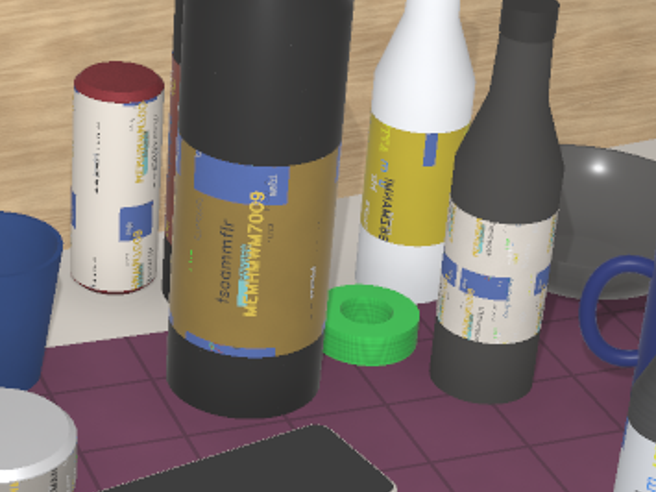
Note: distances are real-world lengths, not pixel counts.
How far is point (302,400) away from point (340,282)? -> Just about 5.9 inches.
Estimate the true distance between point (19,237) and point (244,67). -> It comes to 7.6 inches.
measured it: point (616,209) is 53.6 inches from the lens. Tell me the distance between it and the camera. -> It's 53.6 inches.
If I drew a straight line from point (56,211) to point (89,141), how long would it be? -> I get 14.9 inches.
